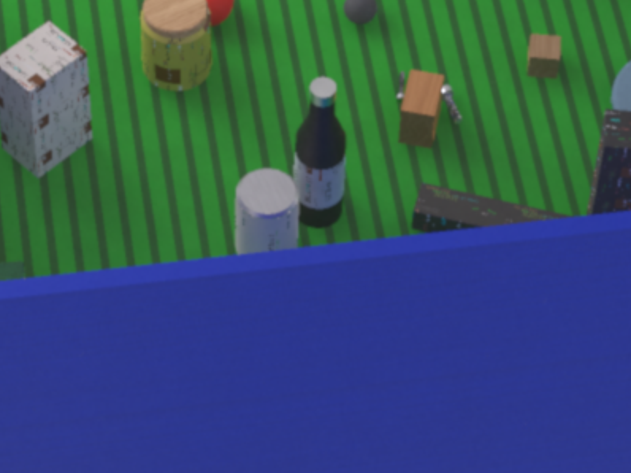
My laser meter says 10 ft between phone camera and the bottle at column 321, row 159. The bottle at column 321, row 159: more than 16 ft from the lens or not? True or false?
false

